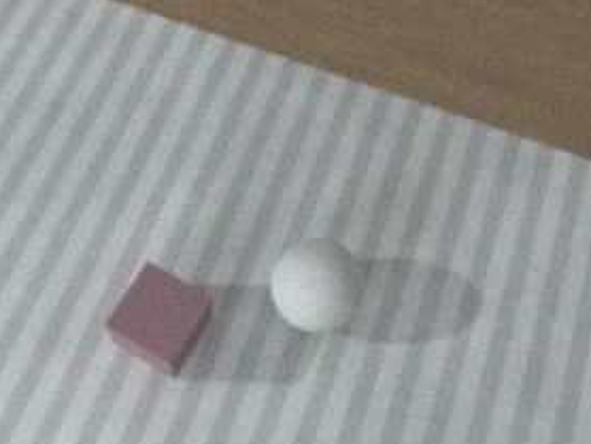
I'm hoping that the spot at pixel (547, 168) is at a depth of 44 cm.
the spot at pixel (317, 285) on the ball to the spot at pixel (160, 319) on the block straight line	6.9 cm
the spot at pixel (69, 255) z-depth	36.3 cm
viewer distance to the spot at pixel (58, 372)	34.1 cm
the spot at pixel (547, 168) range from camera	40.9 cm
